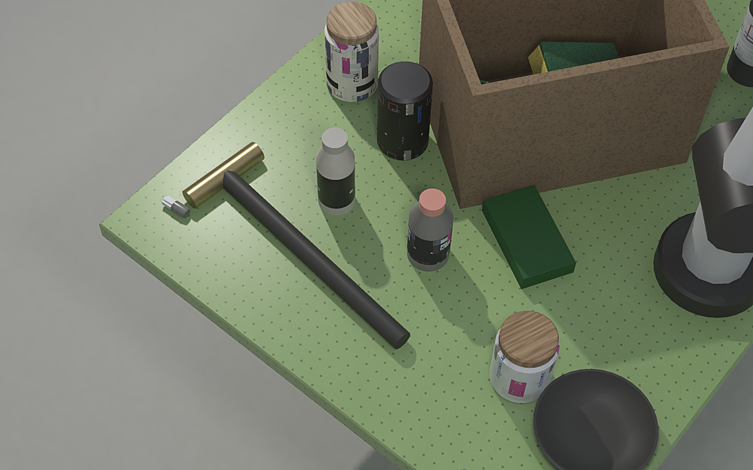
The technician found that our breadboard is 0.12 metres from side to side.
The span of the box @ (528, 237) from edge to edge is 0.07 metres.
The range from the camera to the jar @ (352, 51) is 1.54 metres.
